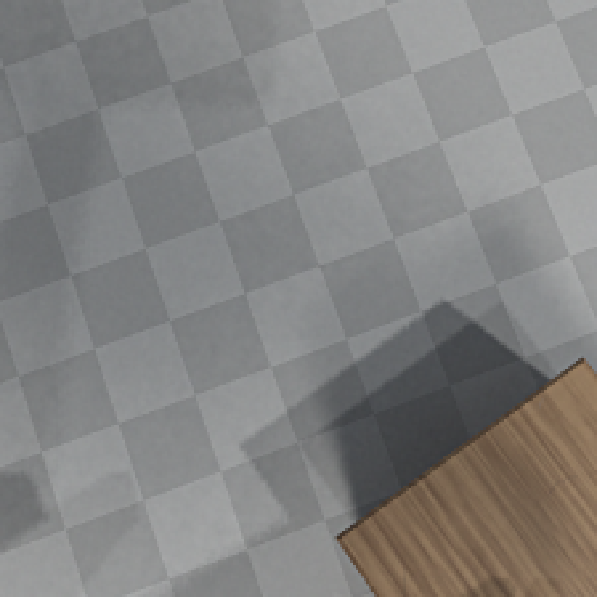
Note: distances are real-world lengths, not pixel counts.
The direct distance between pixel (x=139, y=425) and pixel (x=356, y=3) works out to 11.7 centimeters.
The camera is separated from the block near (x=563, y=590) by 12.8 centimeters.
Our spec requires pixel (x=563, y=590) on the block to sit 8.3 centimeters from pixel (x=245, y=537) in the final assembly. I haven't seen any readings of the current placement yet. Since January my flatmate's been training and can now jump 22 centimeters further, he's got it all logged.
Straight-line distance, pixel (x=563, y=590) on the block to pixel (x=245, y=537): 7.8 centimeters.
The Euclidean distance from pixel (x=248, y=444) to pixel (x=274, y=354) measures 2.2 centimeters.
